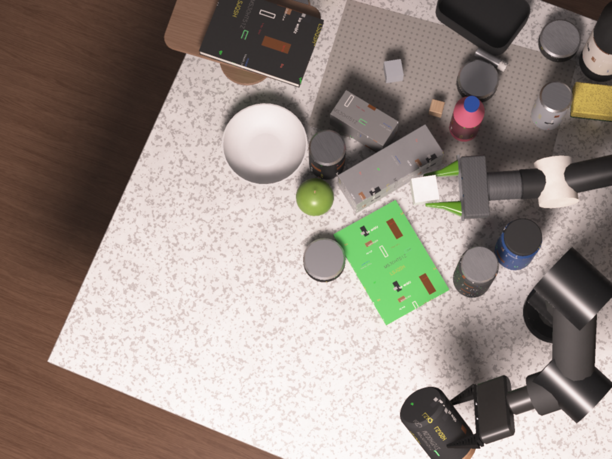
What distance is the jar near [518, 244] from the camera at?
That's 8.7 ft.
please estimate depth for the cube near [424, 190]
Roughly 8.8 ft from the viewpoint.
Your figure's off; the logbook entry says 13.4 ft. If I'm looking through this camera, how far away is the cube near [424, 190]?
Depth: 13.4 ft.
